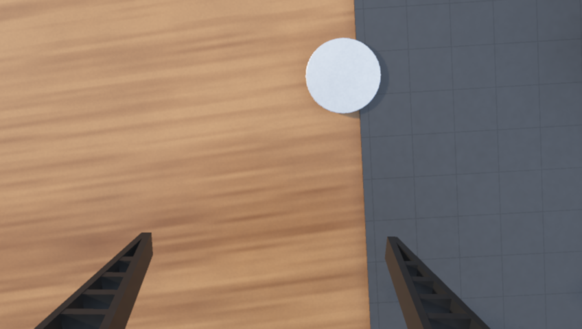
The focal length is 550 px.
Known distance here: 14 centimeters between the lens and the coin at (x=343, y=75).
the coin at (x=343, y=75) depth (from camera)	14 centimeters.
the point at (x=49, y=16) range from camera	14.4 centimeters.
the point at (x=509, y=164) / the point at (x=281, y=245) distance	6.3 centimeters.
